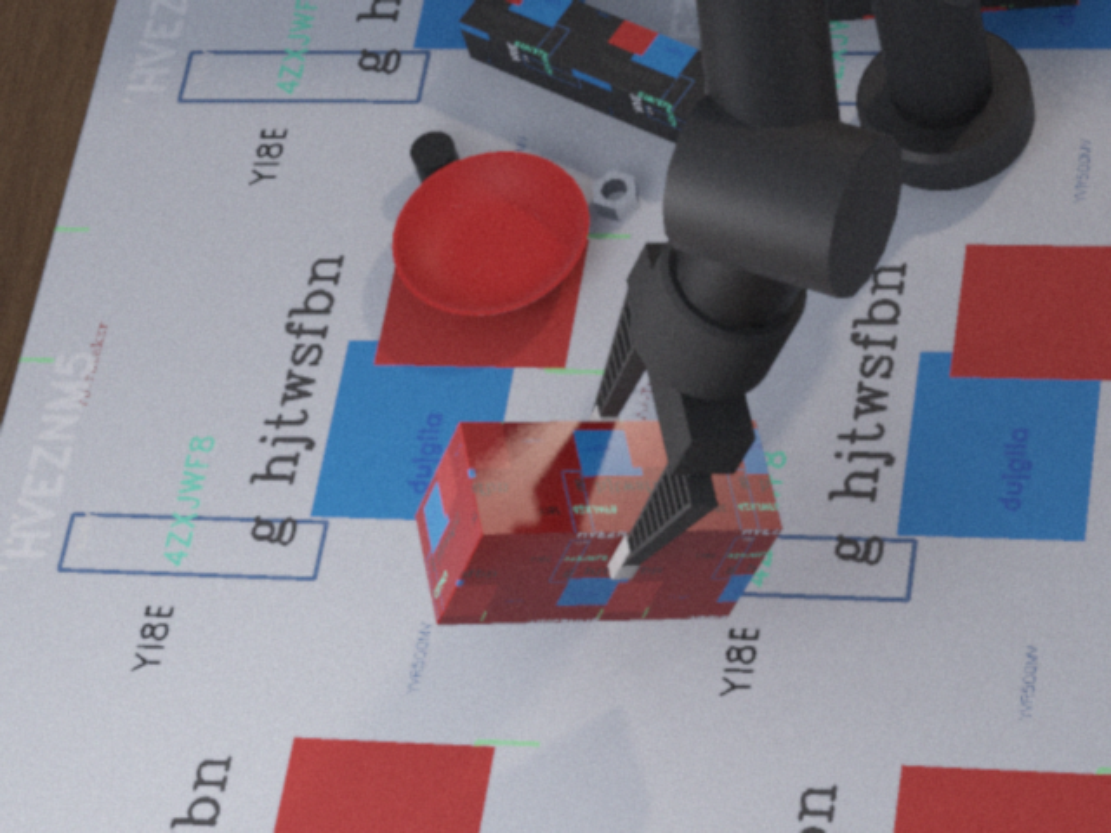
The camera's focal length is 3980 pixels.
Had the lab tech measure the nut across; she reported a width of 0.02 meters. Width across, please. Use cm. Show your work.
Physical size ~ 2.0 cm (as stated)
So the width is 2.0 cm.
